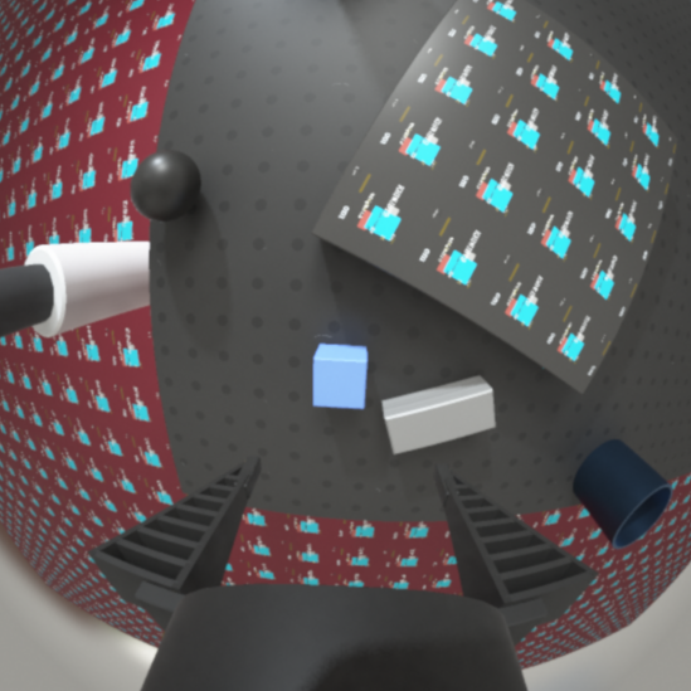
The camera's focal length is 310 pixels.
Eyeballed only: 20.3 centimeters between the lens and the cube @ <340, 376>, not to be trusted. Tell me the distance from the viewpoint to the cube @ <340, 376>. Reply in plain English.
The camera is 19 centimeters from the cube @ <340, 376>.
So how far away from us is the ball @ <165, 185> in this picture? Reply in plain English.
That's 15 centimeters.
